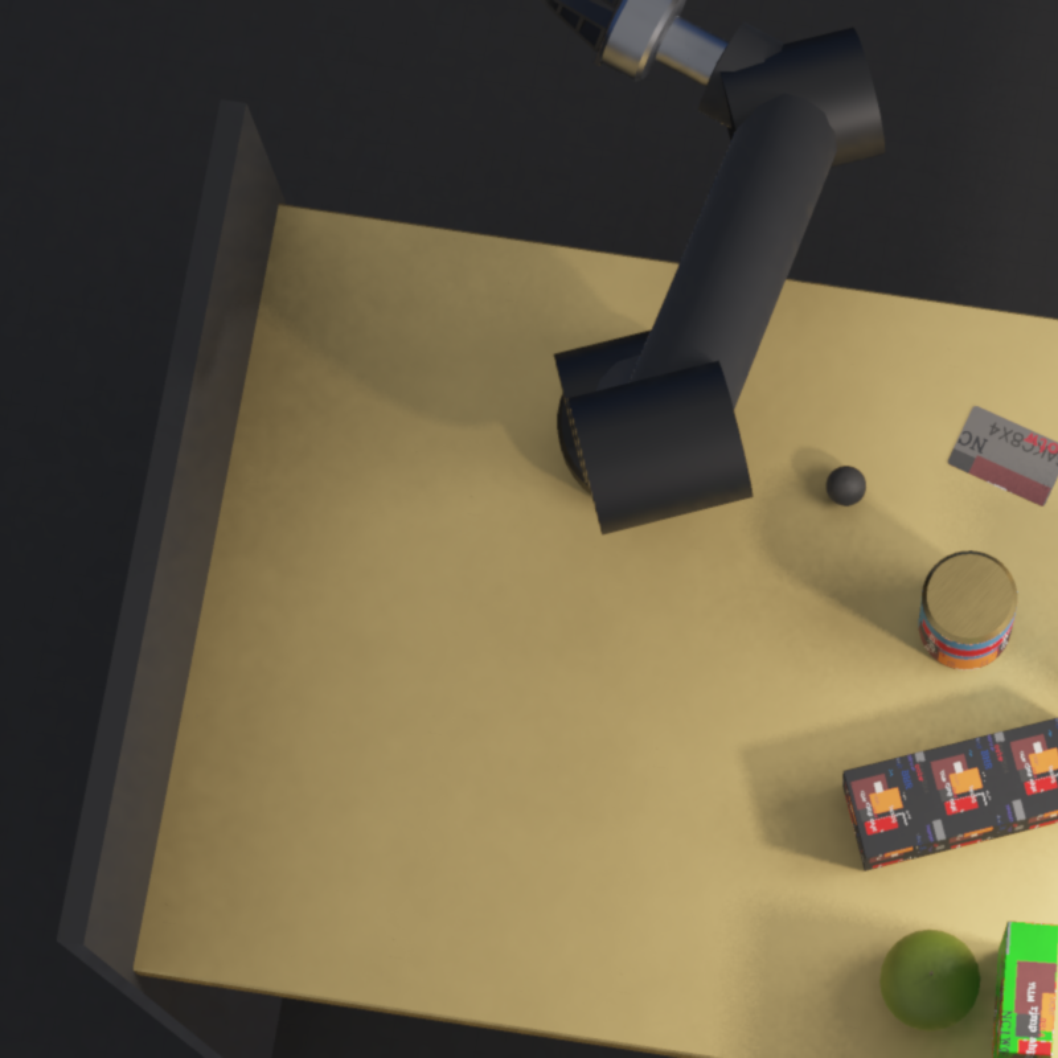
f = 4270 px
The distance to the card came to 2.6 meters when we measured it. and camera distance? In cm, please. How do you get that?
Distance from the camera = 260.0 cm (your figure)
So the depth is 260.0 cm.
